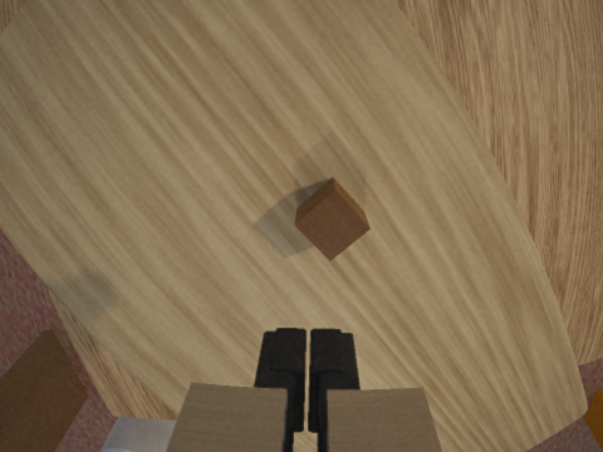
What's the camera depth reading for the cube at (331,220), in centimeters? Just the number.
19.3
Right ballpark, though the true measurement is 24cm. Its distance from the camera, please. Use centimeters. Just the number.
24
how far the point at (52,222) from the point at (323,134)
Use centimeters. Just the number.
24
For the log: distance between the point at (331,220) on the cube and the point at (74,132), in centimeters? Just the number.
20.7
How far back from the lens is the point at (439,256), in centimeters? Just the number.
28.4
